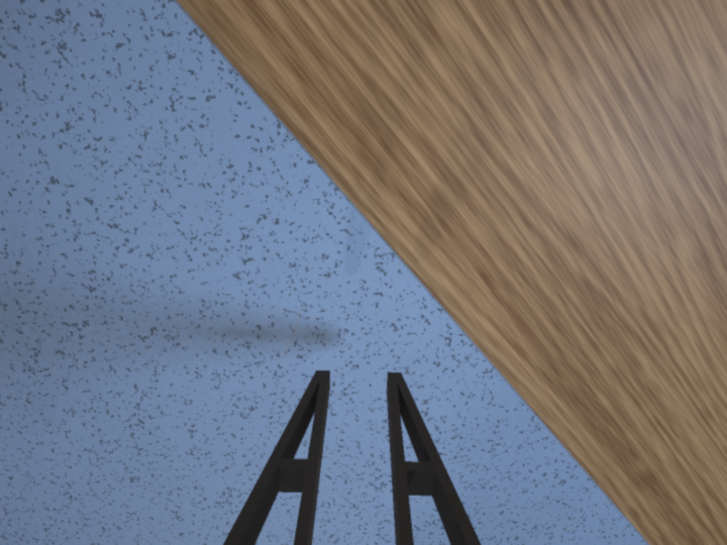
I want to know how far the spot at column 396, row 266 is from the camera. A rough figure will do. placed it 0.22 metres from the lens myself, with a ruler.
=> You said it's 0.22 metres.
